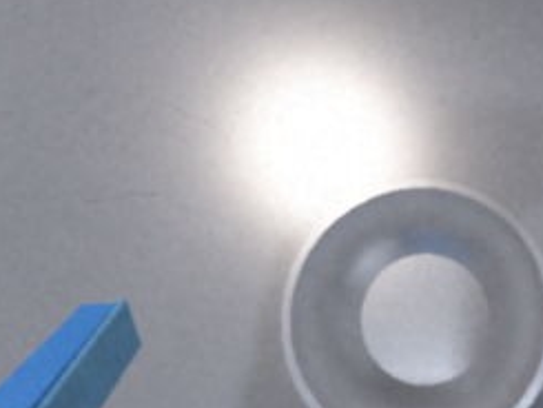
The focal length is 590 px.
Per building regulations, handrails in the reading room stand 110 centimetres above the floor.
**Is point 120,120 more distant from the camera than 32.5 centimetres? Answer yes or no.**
no

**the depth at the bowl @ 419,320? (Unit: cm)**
21.4 centimetres

